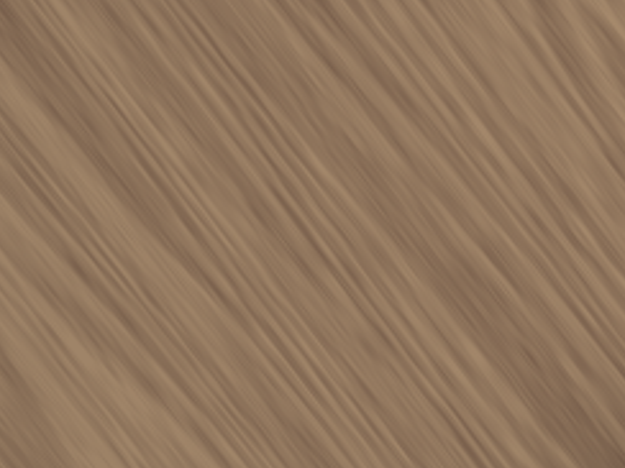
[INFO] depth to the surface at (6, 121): 27.6 centimetres
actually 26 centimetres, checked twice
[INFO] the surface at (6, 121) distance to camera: 26 centimetres
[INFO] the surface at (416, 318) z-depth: 23.7 centimetres
